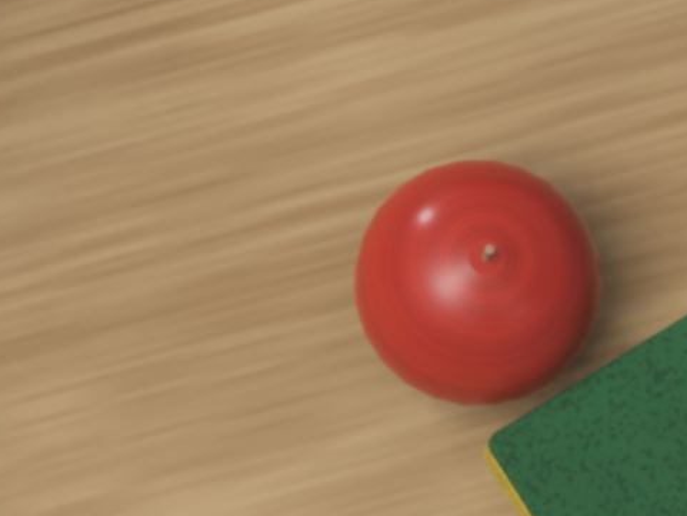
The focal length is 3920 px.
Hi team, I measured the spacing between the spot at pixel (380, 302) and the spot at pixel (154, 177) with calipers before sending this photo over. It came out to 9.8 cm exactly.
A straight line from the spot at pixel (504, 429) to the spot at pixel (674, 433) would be 5.1 cm long.
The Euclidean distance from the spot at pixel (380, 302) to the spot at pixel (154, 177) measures 9.8 cm.
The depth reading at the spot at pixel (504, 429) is 117 cm.
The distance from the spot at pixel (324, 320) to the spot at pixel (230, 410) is 4 cm.
